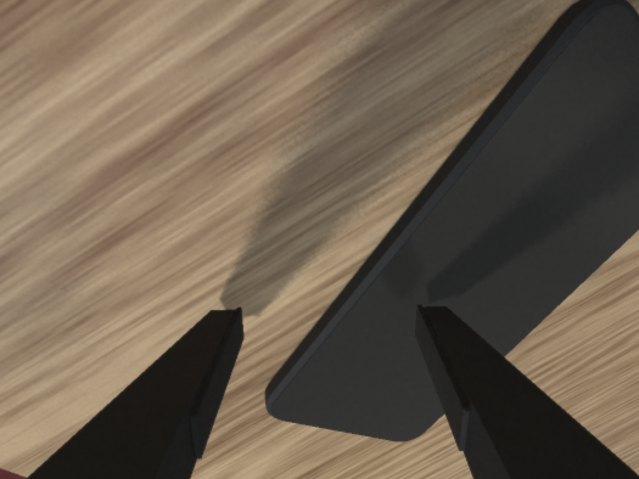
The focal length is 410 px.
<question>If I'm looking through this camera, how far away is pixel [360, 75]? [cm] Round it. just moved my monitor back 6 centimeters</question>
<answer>9</answer>
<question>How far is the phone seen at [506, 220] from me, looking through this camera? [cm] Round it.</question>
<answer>12</answer>
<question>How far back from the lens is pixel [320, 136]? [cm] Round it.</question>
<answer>10</answer>
